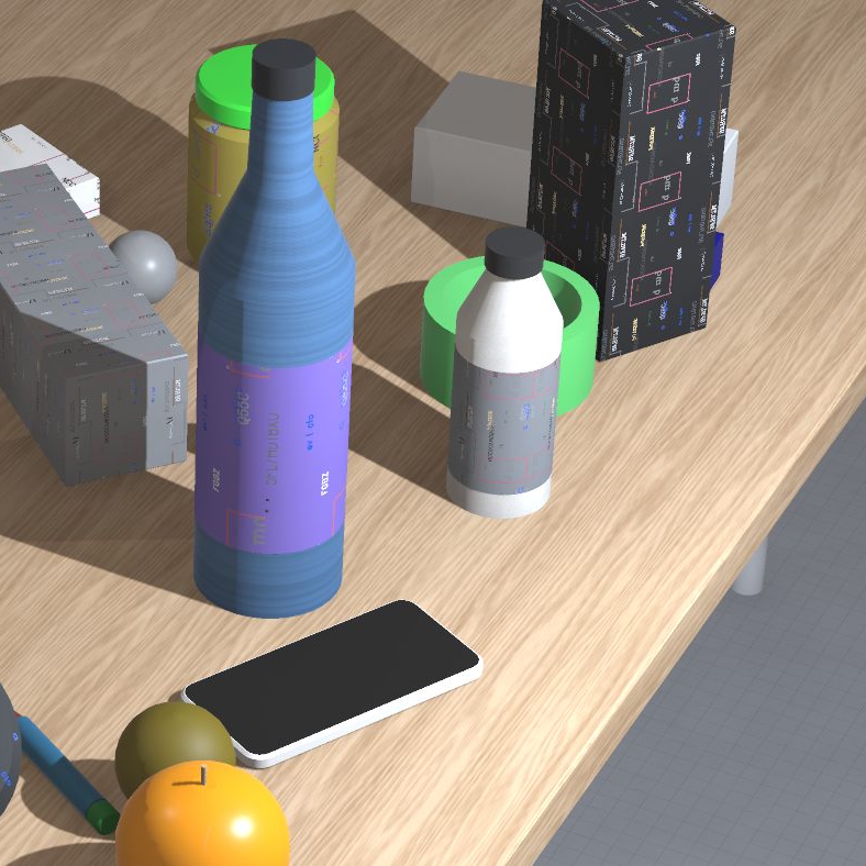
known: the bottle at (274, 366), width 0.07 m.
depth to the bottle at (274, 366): 1.85 m
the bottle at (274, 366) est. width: 0.07 m
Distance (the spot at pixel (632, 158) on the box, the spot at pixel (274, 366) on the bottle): 0.3 m
